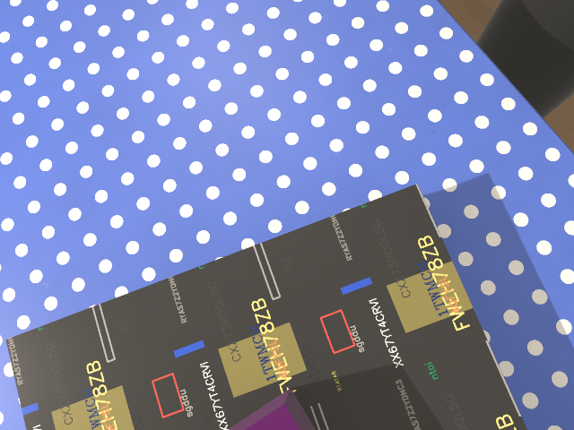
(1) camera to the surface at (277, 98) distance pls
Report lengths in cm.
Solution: 24.9
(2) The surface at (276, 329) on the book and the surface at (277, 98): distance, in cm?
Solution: 12.4
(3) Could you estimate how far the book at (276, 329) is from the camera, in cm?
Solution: 20
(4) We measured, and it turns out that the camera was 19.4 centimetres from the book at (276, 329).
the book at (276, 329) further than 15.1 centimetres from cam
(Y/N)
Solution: Y
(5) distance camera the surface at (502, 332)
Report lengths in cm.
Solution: 21.1
